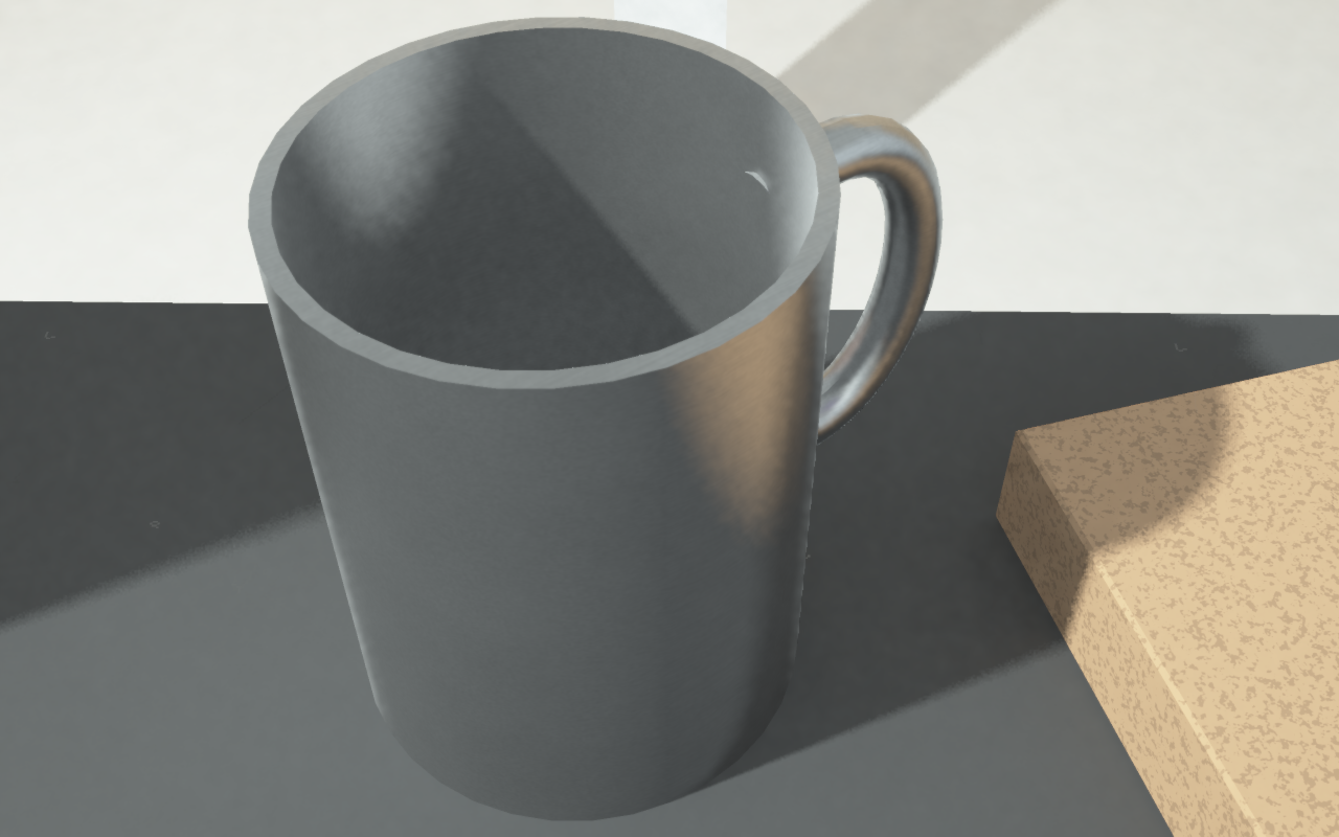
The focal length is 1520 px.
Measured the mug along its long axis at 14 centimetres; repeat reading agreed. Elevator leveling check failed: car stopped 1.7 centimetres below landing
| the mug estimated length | 14 centimetres. |
